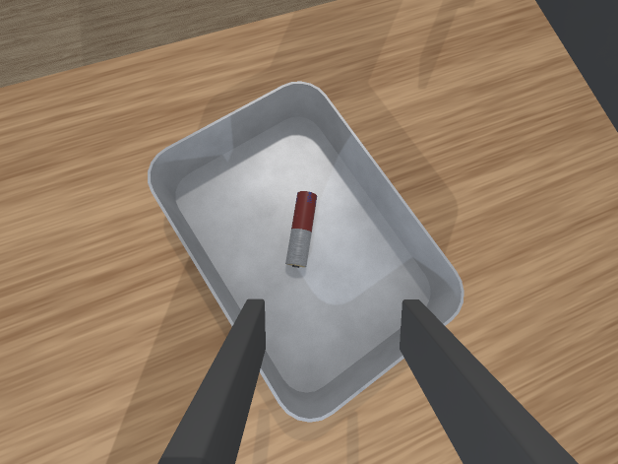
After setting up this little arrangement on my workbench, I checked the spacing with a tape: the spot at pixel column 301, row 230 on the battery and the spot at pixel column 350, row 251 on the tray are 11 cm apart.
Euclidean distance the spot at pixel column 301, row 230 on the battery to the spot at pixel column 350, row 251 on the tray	11 cm
